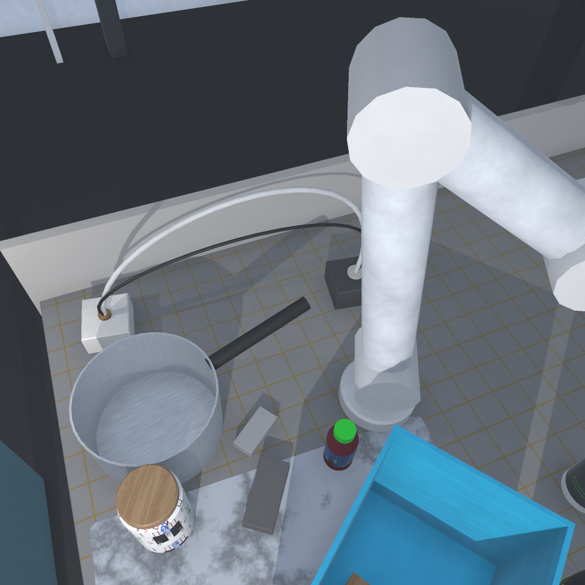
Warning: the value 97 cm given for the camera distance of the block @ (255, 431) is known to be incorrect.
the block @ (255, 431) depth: 79 cm.
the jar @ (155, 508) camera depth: 61 cm.
